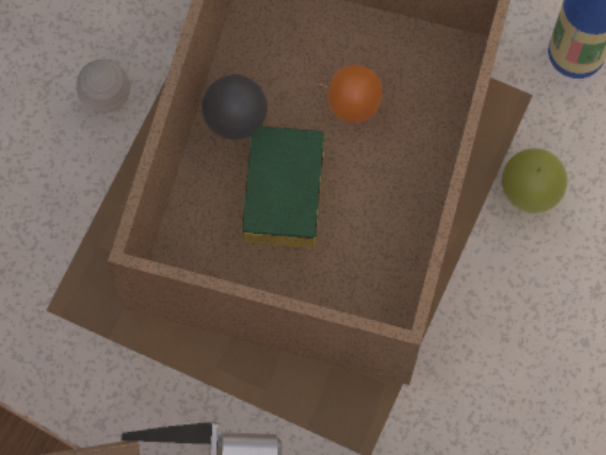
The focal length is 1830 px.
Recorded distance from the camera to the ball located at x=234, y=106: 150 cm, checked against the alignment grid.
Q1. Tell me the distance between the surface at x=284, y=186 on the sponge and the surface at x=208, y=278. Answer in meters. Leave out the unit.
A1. 0.16

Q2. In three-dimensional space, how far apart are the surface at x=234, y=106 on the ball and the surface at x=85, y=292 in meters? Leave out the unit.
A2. 0.2

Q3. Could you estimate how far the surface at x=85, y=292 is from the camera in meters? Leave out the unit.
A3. 1.54

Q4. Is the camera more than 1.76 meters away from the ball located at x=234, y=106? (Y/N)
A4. N.

